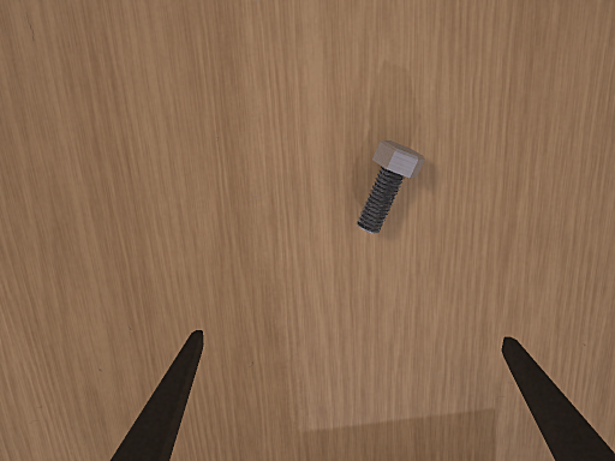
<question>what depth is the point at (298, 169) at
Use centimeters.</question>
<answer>20.9 cm</answer>
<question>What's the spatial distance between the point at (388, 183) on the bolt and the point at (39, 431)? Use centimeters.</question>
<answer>19.4 cm</answer>
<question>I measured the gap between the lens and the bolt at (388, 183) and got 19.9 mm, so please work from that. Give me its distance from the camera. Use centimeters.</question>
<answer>I think there's been a mix-up: it looks like 19.9 cm, not 19.9 mm.</answer>
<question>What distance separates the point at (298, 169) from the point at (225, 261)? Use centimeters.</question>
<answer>4.8 cm</answer>
